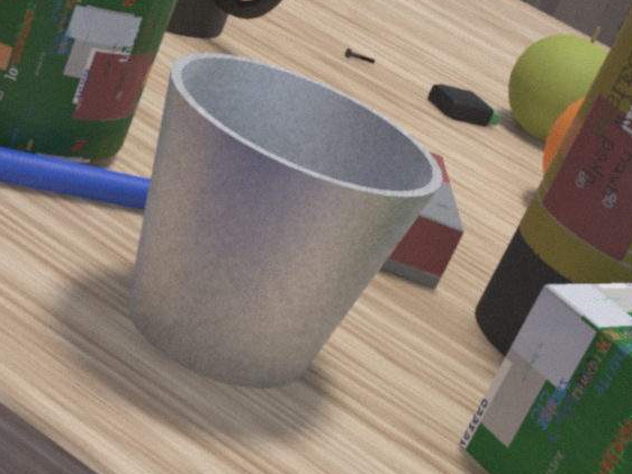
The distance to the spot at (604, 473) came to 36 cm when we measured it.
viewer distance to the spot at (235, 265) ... 35 cm
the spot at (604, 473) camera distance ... 36 cm
